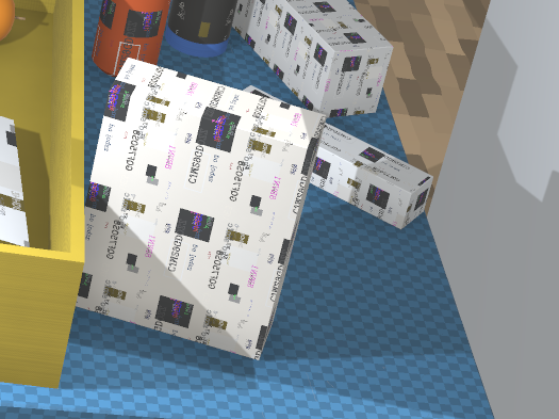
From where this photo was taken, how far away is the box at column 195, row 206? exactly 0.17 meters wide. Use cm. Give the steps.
Actual size ≈ 17.0 cm (from the question)
Endpoints: (89, 181), (294, 235)
Size in pixels = √((294 − 89)² + (235 − 181)²) = 212 px
Focal length ≈ 2330 px
Distance = focal length × actual size / size in pixels = 2330 × 17.0 / 212 = 186.8 cm
